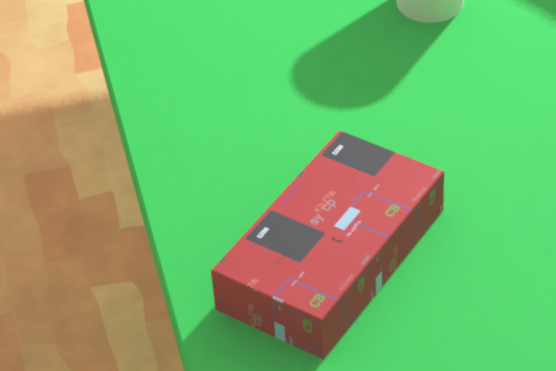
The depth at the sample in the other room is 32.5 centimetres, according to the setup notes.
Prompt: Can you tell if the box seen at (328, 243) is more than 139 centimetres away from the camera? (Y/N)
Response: N.

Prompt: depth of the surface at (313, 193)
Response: Roughly 114.1 centimetres.

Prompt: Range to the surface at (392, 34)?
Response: Roughly 132.9 centimetres.

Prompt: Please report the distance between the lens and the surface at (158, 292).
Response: Roughly 201.2 centimetres.

